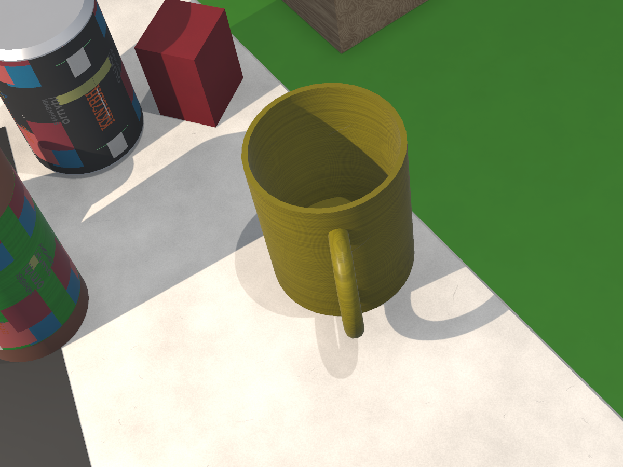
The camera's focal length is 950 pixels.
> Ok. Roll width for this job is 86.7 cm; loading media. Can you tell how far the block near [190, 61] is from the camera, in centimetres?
Somewhere near 55.6 centimetres.
